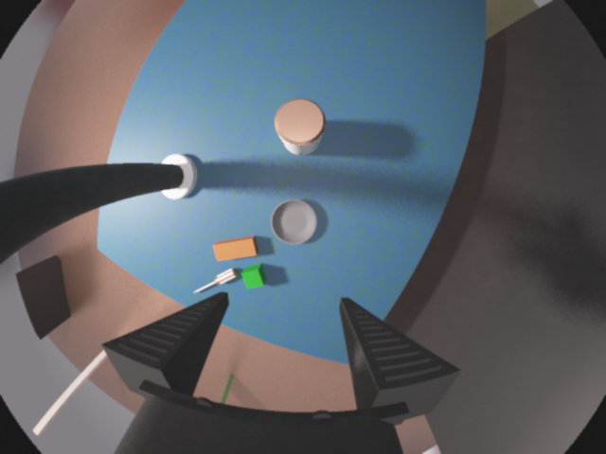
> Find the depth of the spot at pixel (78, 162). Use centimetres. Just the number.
103.3
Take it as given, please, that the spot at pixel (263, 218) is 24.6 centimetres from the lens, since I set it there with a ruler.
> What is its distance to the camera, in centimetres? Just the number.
24.6
